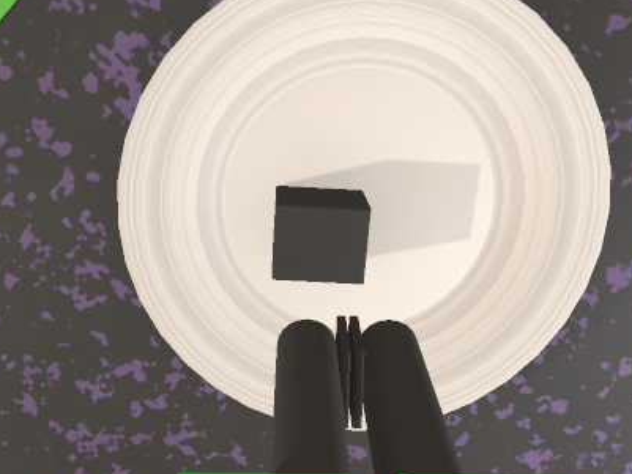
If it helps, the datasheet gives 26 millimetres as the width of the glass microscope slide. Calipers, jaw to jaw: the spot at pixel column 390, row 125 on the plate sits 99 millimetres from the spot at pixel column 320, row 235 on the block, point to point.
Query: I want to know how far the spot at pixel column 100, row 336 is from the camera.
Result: The camera is 595 millimetres from the spot at pixel column 100, row 336.
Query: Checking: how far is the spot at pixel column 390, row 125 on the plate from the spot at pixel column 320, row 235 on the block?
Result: 99 millimetres, going by the figure you gave.
